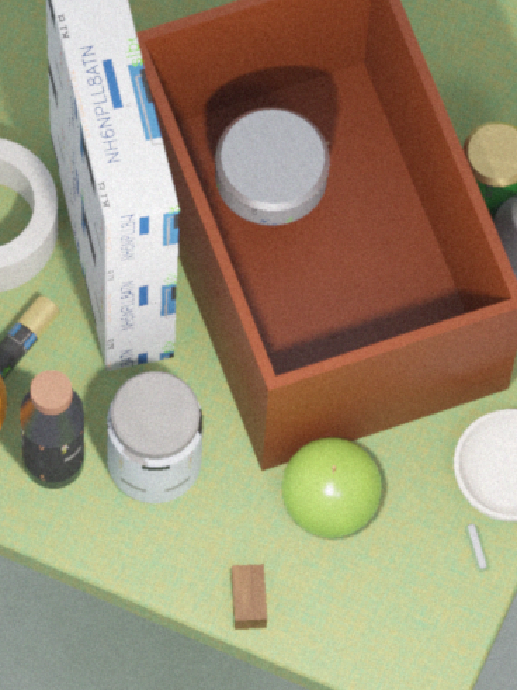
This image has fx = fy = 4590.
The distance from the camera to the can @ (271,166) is 3.4m.
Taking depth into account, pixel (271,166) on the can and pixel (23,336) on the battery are 0.2m apart.
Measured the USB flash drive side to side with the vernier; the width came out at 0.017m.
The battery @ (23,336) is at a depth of 3.5m.
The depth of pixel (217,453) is 3.5m.
